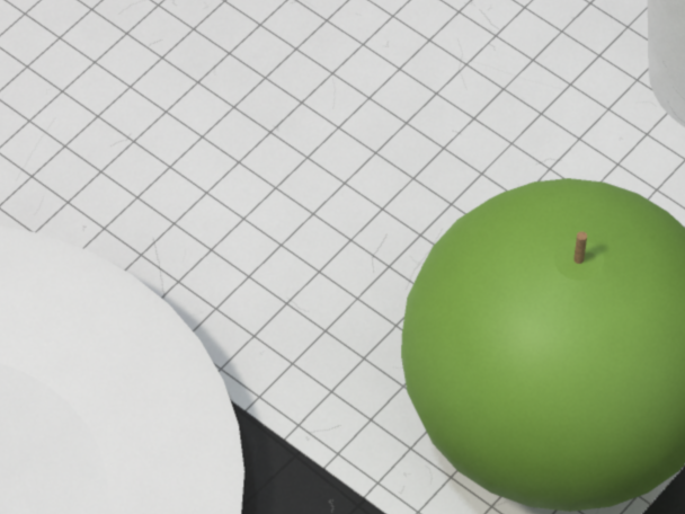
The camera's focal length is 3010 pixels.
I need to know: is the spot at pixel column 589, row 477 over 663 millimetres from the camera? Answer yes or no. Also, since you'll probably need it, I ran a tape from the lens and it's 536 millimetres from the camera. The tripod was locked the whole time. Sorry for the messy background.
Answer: no
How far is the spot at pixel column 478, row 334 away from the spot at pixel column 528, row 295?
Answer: 11 millimetres
